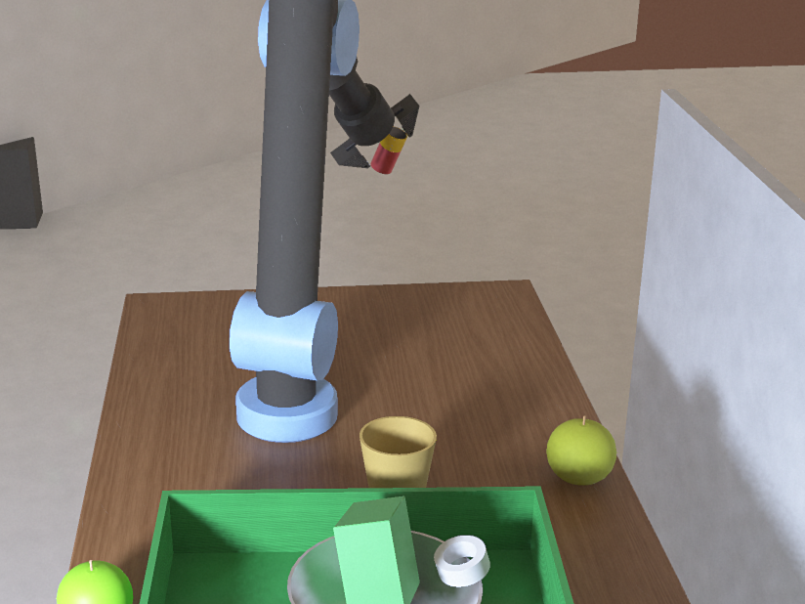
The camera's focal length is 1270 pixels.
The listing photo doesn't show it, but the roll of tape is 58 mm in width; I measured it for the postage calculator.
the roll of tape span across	58 mm
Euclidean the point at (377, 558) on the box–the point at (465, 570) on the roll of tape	108 mm
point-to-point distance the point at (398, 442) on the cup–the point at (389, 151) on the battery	658 mm
